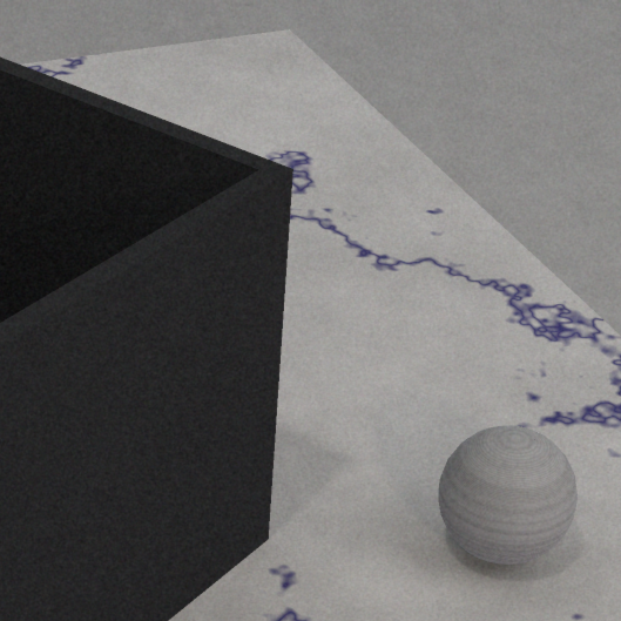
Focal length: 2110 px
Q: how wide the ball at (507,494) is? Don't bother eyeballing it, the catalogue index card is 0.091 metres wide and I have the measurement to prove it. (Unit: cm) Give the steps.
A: Distance ≈ 59.6 cm
Edges: (459, 543), (556, 446)
Size in the image = sqrt((556 - 459)^2 + (543 - 446)^2) = 137 px
True size = distance * size in the image / focal length = 59.6 * 137 / 2110 = 3.9 cm
